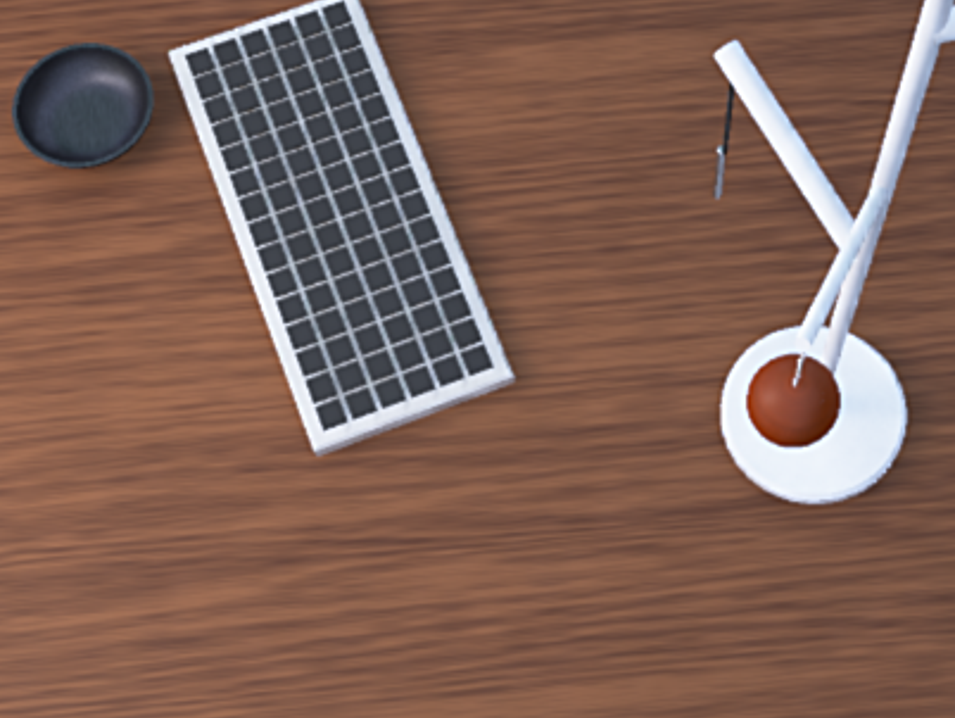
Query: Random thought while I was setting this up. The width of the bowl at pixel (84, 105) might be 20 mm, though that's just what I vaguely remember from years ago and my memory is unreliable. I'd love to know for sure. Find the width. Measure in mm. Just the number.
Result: 87
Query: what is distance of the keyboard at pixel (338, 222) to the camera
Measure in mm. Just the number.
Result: 1079
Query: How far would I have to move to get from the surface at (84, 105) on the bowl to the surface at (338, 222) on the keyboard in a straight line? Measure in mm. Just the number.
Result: 196
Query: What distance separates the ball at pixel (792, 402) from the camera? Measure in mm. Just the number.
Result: 741
